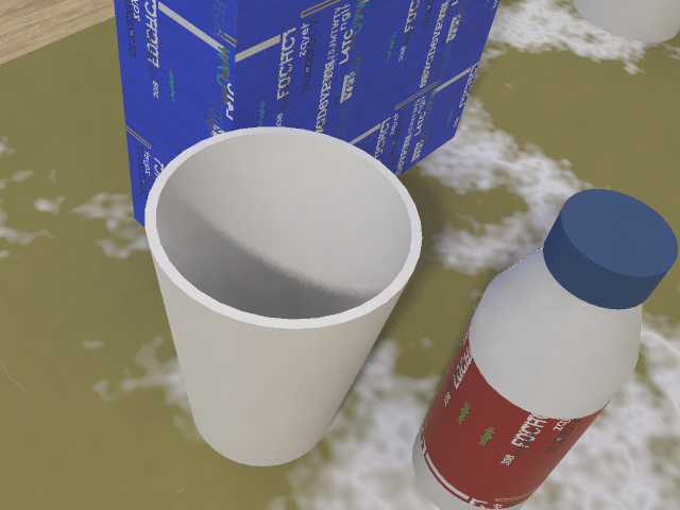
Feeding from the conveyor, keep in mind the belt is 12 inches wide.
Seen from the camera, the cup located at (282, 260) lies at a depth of 10.7 inches.
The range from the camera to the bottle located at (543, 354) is 7.7 inches.
